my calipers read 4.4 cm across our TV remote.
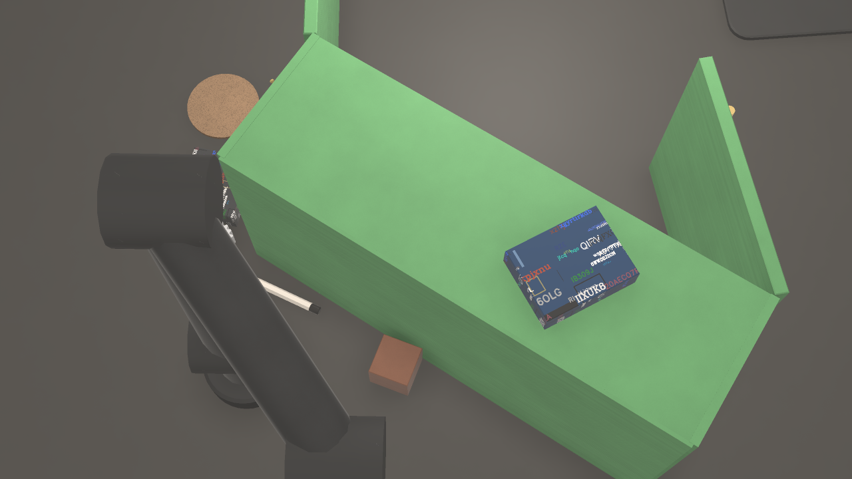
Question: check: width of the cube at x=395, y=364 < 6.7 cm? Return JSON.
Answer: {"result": true}

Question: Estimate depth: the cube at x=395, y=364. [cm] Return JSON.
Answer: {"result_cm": 119.9}

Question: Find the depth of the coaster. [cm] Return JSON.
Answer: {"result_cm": 136.5}

